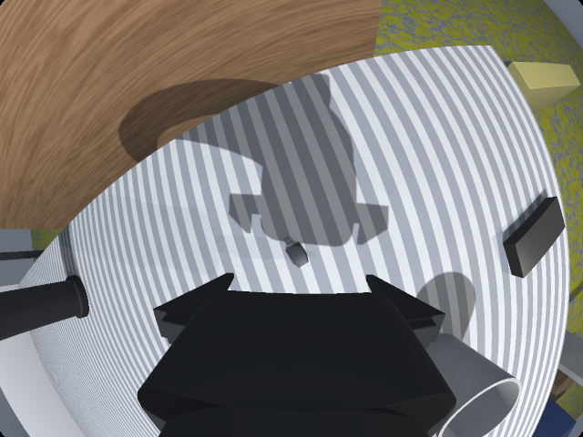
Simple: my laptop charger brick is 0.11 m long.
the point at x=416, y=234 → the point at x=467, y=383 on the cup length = 0.143 m
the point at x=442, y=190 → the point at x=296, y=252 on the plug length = 0.159 m
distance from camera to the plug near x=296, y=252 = 0.21 m
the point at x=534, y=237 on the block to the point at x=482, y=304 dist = 0.098 m
